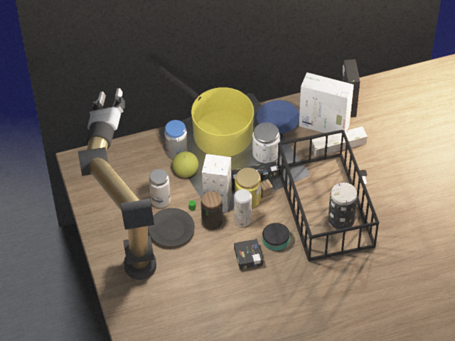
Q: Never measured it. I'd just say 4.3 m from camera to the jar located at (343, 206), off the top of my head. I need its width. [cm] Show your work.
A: Depth ≈ 412.6 cm
Opposite edges: (329, 204), (355, 207)
Apparent size = √((355 − 329)² + (207 − 204)²) = 26 px
Focal length ≈ 1360 px
Actual size = depth × apparent size ÷ focal length = 412.6 × 26 ÷ 1360 = 7.9 cm
